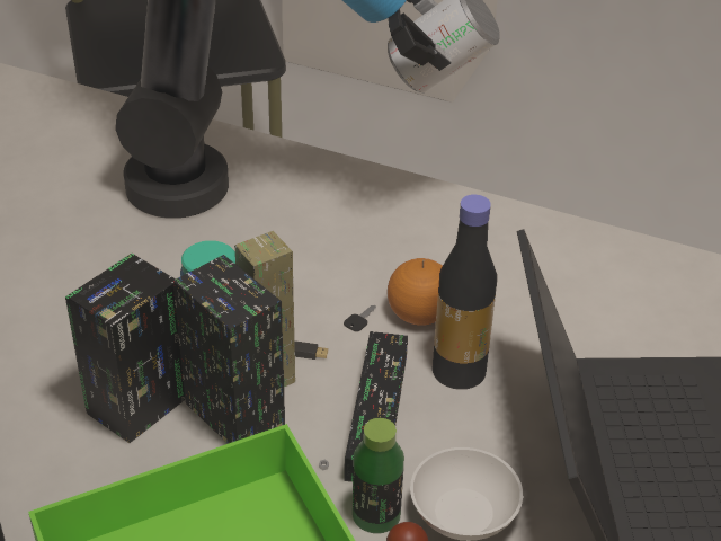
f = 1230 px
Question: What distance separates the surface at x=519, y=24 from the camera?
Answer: 370.4 centimetres

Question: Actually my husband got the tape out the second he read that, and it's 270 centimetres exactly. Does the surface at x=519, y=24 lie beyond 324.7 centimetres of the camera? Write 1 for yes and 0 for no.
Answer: 0

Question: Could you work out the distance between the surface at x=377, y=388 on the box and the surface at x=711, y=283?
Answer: 33.7 centimetres

